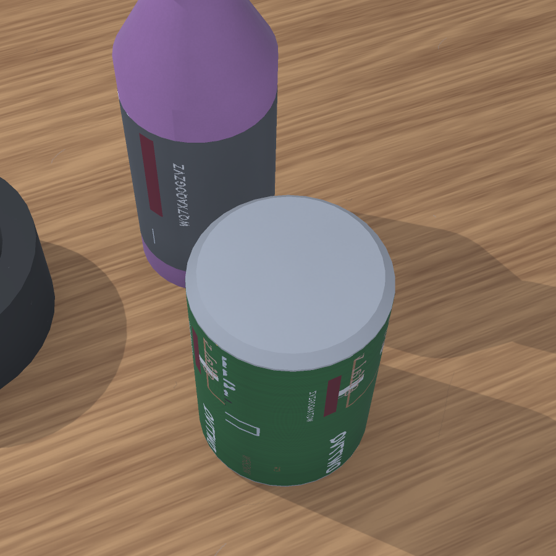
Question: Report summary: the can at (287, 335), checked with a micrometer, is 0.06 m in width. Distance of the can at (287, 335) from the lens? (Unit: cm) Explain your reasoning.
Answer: Actual span = 6.0 cm (as stated)
Endpoints: (188, 318), (380, 361)
Span in the image = √((380 - 188)² + (361 - 318)²) = 197 px
Focal length ≈ 980 px
Distance from the camera = focal length × actual span / span in the image = 980 × 6.0 / 197 = 29.8 cm
